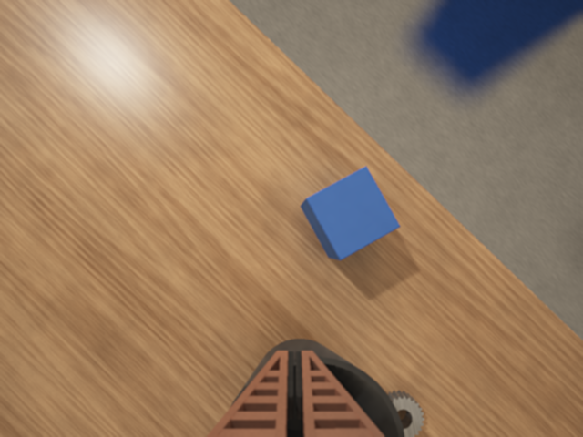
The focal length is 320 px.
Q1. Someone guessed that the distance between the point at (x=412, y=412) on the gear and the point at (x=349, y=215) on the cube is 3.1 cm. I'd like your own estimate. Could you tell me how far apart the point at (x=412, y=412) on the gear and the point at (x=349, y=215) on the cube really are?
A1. ~14.5 cm

